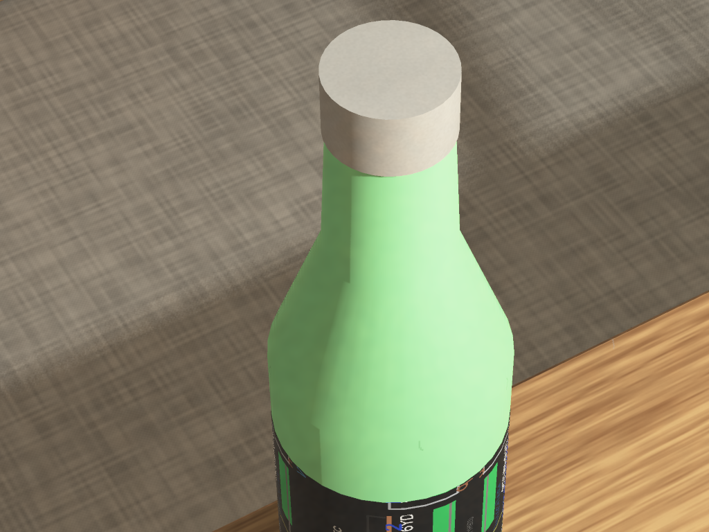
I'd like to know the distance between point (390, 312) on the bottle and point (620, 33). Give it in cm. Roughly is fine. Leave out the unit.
123
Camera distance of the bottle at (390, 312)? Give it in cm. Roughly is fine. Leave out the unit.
47
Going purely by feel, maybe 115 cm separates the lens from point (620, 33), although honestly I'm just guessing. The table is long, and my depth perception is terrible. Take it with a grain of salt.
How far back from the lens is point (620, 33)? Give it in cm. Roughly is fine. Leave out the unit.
168
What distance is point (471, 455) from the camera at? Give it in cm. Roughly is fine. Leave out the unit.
51
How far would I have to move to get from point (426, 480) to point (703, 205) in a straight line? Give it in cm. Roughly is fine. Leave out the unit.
108
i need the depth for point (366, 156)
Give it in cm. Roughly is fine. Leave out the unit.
44
